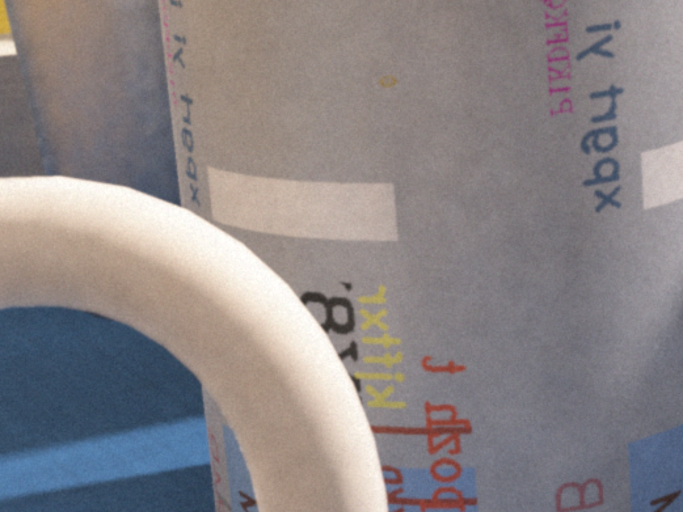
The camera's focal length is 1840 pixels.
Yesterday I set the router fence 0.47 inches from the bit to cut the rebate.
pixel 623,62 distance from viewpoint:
8.2 inches
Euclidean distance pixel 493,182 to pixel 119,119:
5.9 inches
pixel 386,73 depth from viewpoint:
8 inches
